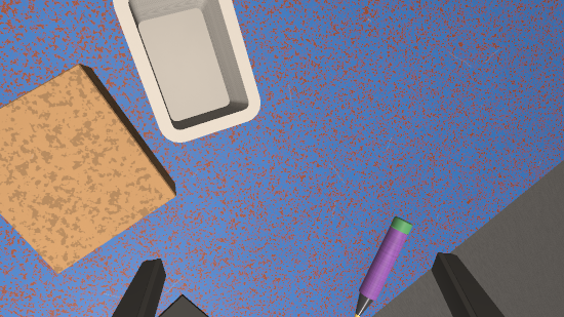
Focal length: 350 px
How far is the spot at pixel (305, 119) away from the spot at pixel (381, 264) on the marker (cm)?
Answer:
16.2
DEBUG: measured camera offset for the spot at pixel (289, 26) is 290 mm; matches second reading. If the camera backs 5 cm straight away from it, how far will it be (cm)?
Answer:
34
